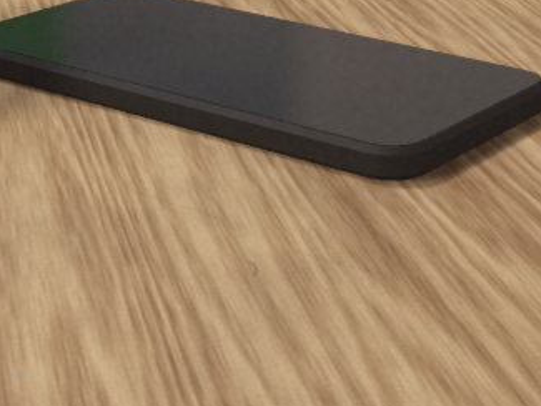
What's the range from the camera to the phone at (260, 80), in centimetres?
38.2
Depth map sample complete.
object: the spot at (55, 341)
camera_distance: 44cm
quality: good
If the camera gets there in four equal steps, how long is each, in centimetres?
11
